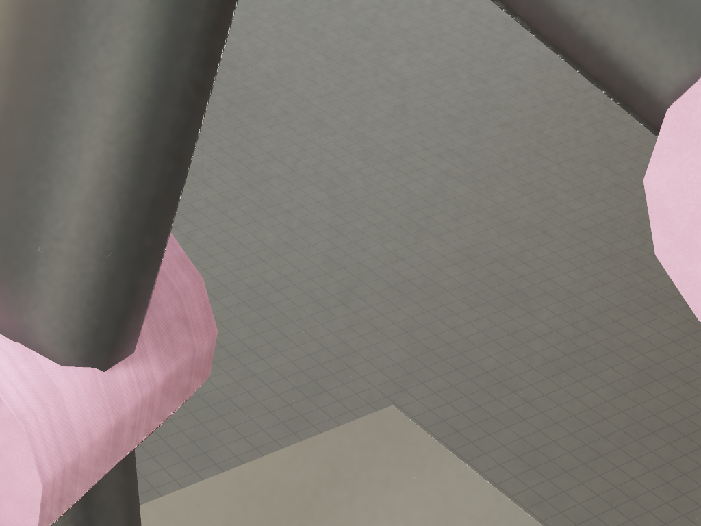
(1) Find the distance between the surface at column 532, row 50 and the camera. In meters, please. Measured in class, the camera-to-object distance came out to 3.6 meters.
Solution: 3.6 m
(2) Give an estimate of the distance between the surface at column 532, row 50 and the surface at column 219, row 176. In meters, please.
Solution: About 0.872 m
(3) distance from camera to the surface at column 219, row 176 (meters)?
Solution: About 3.083 m
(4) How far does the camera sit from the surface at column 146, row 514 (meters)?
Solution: About 0.797 m
